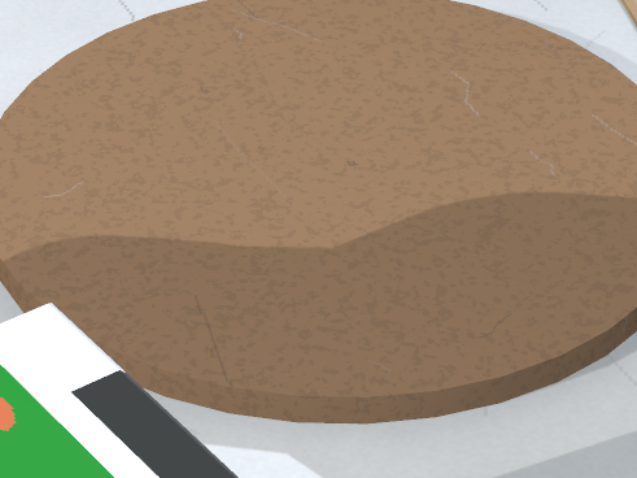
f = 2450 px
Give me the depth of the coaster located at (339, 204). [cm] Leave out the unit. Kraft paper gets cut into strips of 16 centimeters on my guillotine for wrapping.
31.2

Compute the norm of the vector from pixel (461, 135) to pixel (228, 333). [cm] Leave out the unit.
5.2

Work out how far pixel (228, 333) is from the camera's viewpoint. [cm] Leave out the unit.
29.1

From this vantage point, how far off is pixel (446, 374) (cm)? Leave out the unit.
28.5

